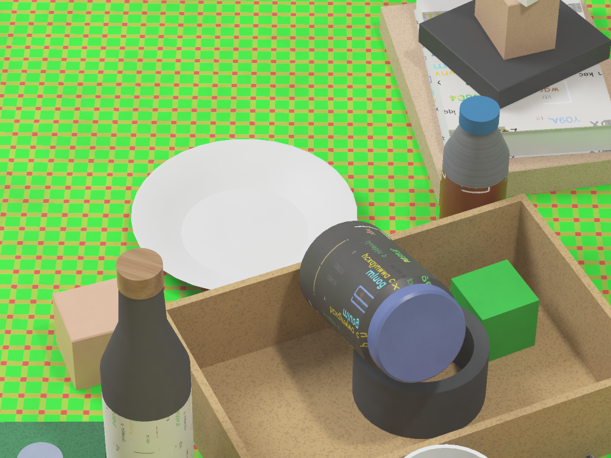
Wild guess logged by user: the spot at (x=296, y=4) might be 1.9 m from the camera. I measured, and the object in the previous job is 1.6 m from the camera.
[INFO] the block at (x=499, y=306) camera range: 1.74 m.
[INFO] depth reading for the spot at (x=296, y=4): 2.09 m.
